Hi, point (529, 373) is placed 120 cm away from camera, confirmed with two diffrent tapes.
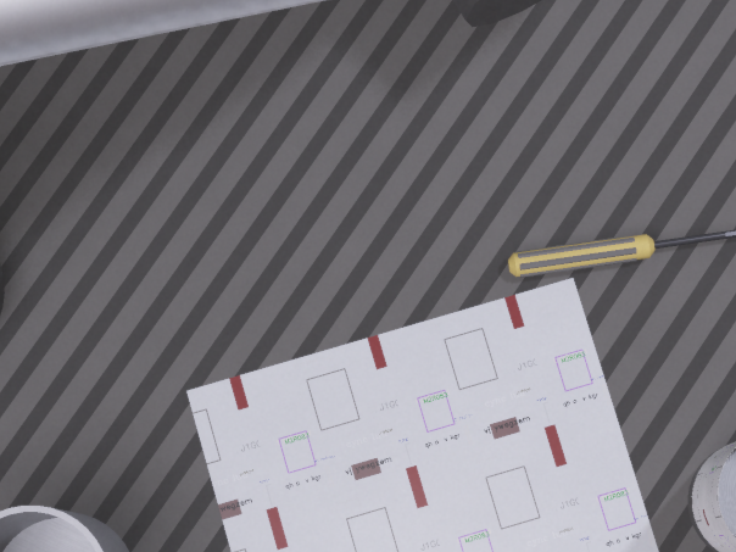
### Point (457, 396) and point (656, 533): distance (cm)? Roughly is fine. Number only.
15

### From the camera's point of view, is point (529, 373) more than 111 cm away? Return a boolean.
true

